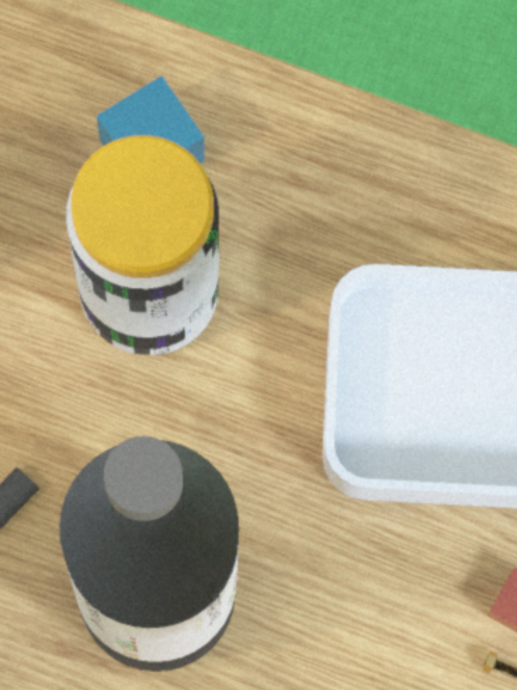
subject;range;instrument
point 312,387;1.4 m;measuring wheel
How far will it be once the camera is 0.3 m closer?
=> 1.1 m.
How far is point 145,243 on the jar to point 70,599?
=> 0.21 m.
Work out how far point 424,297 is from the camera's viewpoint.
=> 1.41 m.
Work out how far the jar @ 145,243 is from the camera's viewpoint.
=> 1.25 m.
